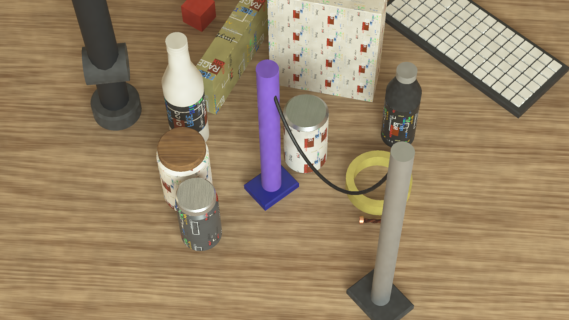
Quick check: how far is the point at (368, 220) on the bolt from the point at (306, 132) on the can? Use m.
Straight-line distance, the point at (368, 220) on the bolt to the point at (306, 132) on the can: 0.16 m.
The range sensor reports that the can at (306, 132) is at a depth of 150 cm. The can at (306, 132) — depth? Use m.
The can at (306, 132) is at a depth of 1.5 m.
